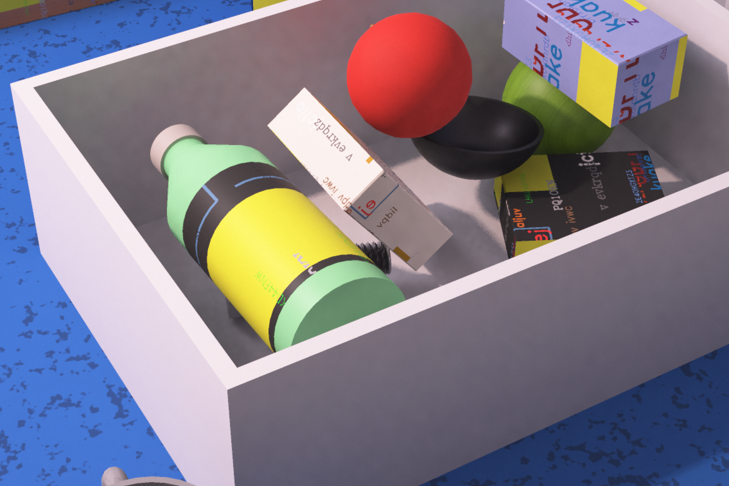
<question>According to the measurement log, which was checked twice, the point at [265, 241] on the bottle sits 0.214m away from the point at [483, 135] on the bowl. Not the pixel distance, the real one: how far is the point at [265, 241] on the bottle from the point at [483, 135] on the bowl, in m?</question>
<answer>0.214m</answer>
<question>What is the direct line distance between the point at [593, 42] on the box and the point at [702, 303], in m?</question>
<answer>around 0.142m</answer>
